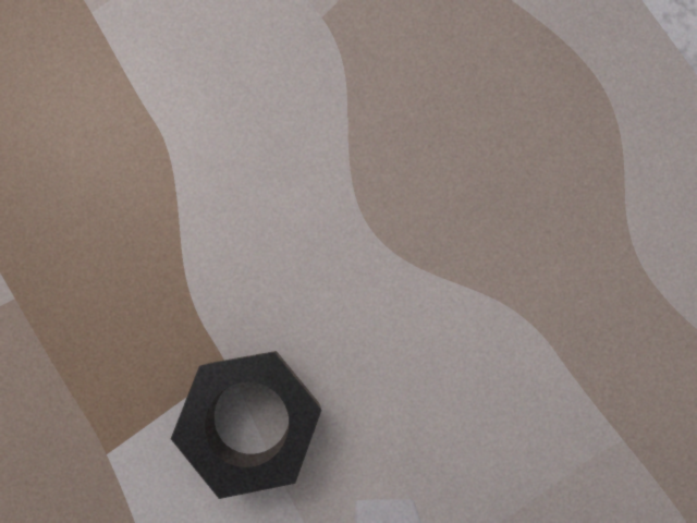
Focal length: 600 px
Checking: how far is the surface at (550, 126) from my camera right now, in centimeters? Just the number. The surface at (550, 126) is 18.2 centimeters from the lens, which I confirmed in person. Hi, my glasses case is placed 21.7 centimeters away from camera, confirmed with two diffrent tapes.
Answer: 18.2
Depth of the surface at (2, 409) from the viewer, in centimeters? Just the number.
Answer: 15.9
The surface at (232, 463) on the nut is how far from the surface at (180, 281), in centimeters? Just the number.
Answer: 5.1
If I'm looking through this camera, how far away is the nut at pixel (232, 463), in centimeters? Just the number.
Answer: 14.7
